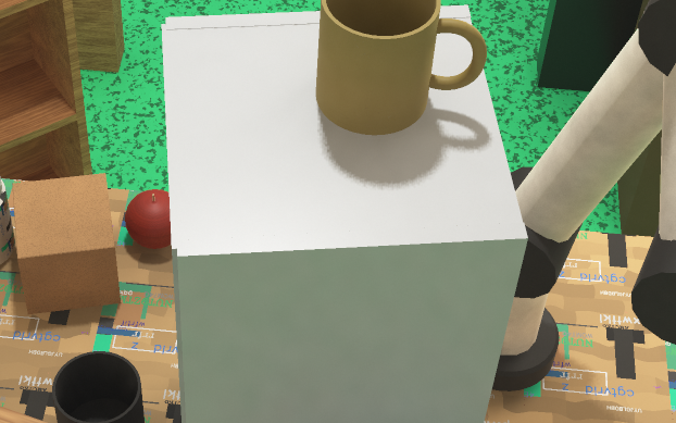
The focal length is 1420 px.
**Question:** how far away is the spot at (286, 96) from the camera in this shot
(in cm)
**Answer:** Approx. 103.8 cm

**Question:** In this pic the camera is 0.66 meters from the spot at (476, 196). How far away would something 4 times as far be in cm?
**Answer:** 264 cm

